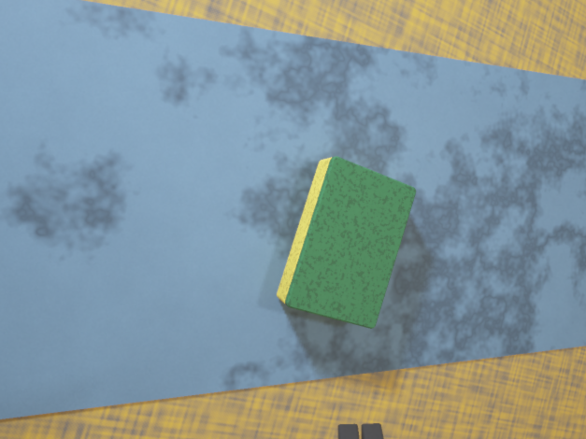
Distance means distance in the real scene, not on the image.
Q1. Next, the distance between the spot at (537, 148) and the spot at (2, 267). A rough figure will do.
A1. Roughly 38 centimetres.

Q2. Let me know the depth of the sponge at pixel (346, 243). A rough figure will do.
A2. Roughly 27 centimetres.

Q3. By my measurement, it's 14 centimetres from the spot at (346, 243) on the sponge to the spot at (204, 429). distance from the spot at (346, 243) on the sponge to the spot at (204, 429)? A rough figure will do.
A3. 14 centimetres.

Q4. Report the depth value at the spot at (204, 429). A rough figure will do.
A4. Roughly 26 centimetres.

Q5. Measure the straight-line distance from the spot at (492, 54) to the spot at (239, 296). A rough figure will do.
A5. Roughly 25 centimetres.

